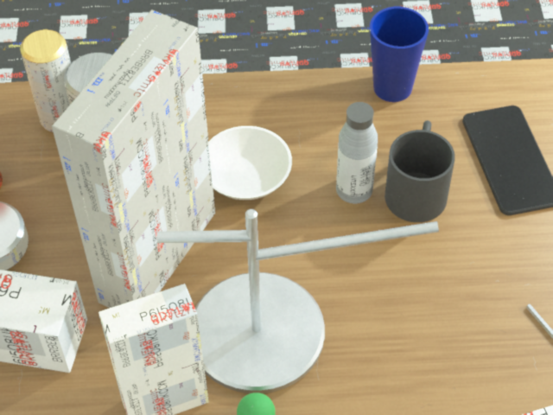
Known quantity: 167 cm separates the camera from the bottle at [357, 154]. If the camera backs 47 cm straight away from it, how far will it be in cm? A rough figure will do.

214 cm

